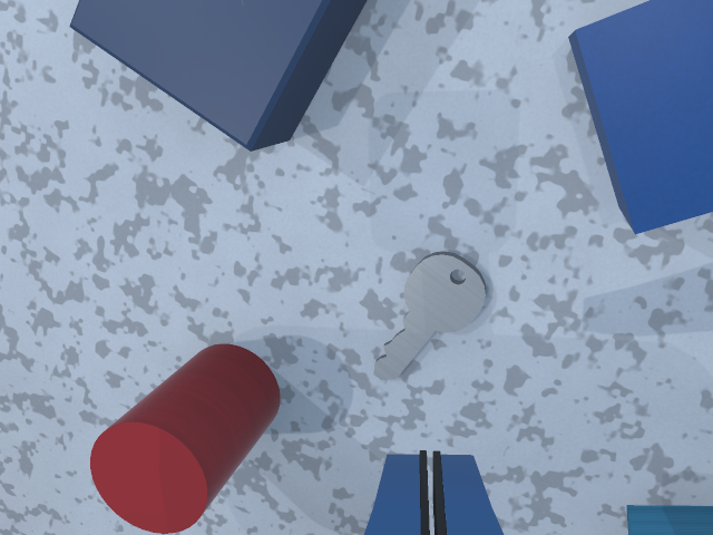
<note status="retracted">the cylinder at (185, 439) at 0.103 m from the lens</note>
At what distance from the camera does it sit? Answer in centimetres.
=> 14.3 centimetres
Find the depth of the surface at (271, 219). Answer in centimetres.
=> 16.7 centimetres
